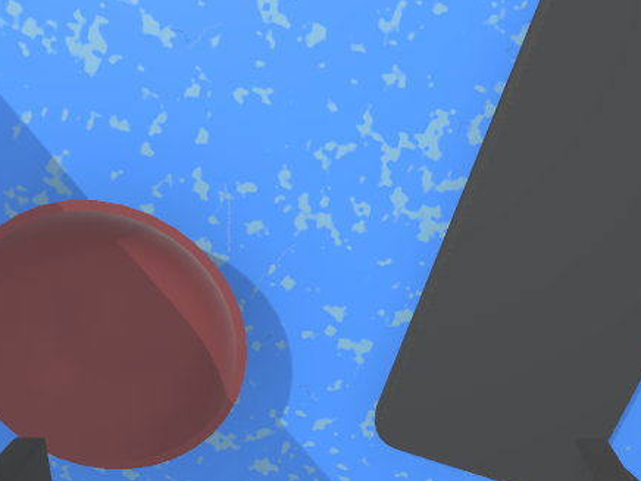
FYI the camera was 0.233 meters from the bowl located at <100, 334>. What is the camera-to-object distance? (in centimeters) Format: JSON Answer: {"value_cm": 23.3}
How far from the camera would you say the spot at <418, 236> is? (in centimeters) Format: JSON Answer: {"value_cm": 22.1}
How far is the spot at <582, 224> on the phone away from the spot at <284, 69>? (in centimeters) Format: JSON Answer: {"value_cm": 10.1}
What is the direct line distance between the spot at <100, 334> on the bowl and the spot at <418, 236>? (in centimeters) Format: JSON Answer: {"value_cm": 10.9}
